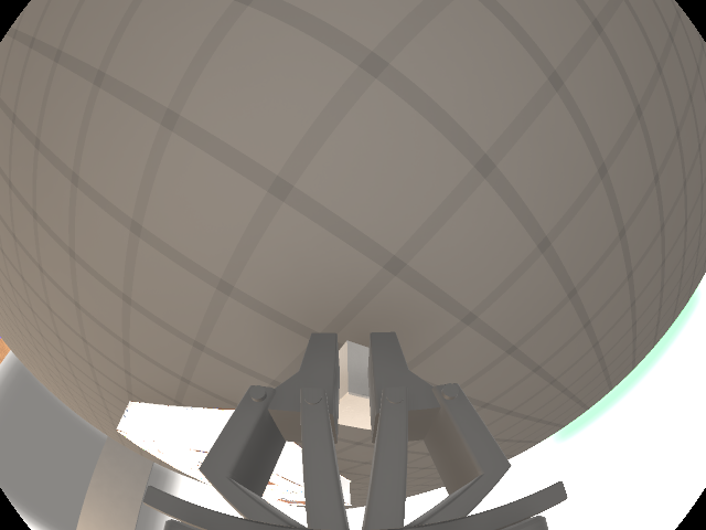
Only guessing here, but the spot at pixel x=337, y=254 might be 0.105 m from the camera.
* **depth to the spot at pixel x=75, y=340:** 0.118 m
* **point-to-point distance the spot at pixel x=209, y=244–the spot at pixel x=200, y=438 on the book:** 0.141 m
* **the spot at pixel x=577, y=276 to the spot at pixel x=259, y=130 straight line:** 0.15 m
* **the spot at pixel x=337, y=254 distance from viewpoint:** 0.087 m
